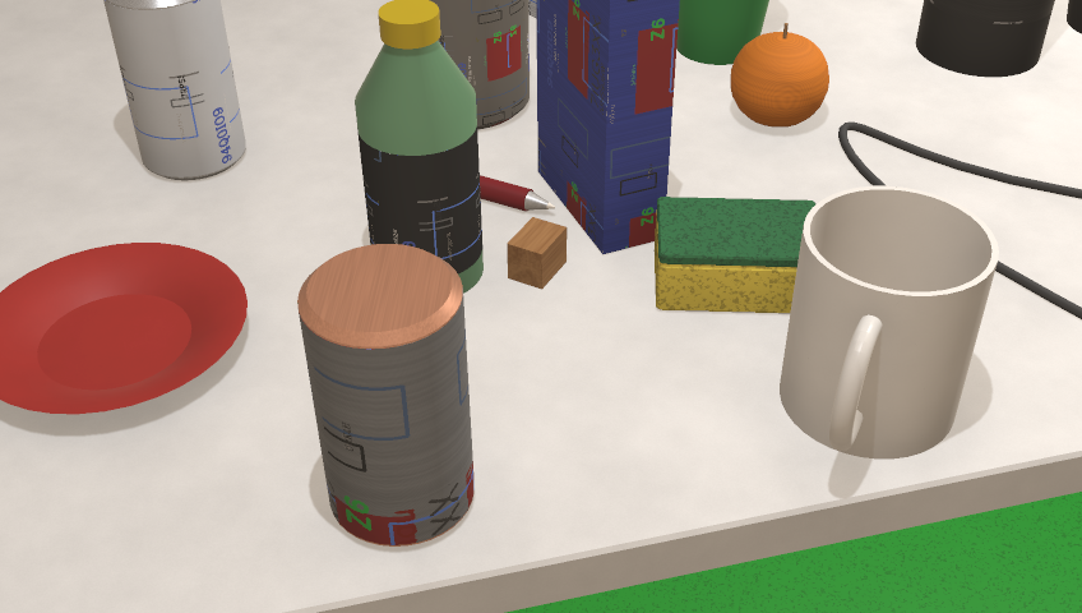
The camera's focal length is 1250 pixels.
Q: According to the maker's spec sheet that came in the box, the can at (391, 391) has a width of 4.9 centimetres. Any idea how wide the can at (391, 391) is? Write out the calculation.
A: True size = 4.9 cm (your figure)
No estimate is needed, so the answer is 4.9 cm.
